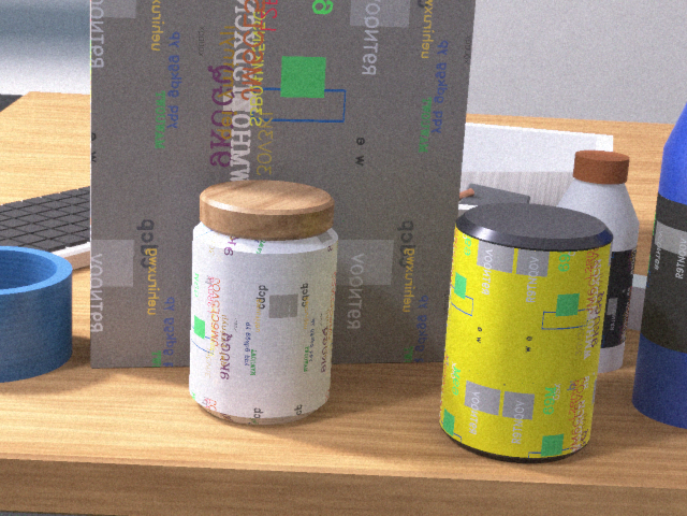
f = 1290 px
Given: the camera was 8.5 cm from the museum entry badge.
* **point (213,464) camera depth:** 59 cm
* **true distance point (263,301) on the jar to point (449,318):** 8.9 cm
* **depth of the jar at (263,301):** 61 cm
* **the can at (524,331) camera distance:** 58.6 cm
